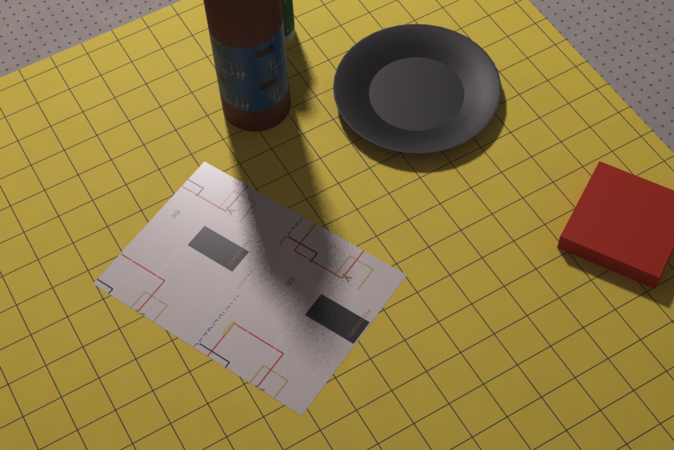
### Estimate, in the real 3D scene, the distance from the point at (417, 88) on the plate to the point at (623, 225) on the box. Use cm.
Roughly 32 cm in a straight line.

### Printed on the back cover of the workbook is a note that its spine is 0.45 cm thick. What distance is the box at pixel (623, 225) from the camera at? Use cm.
Somewhere near 131 cm.

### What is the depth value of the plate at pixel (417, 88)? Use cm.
Roughly 146 cm from the viewpoint.

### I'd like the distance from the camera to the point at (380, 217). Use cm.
Its depth is about 136 cm.

